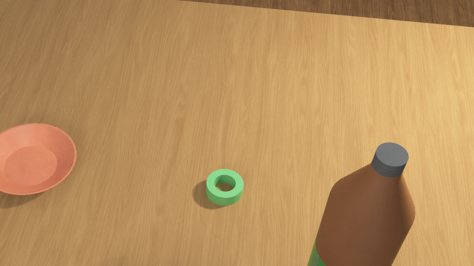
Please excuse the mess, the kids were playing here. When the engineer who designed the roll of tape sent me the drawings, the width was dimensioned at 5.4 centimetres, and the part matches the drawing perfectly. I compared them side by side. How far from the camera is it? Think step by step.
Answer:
True size ≈ 5.4 cm, as given
Endpoints: (206, 187), (242, 187)
Apparent size = 242 - 206 = 36 px
Focal length ≈ 640 px
Distance from the camera = focal length · true size / apparent size = 640 · 5.4 / 36 = 96.0 cm
